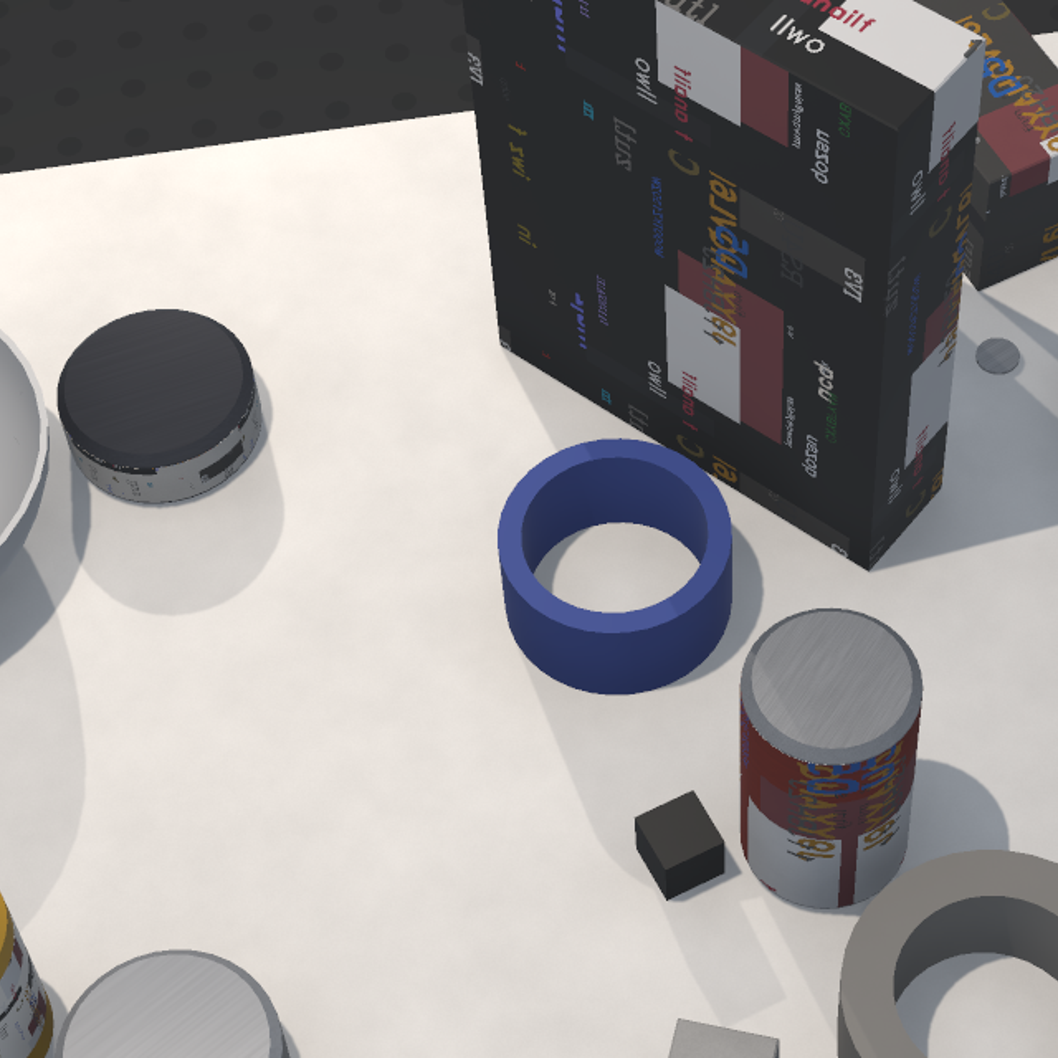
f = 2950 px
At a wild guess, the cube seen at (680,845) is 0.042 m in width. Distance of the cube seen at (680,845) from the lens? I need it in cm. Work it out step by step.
Actual size ≈ 3.0 cm
Edge pixels: (645, 862), (714, 827)
Size in pixels = sqrt((714 - 645)^2 + (862 - 827)^2) = 77 px
Depth = focal length * actual size / size in pixels = 2950 * 3.0 / 77 = 114.9 cm
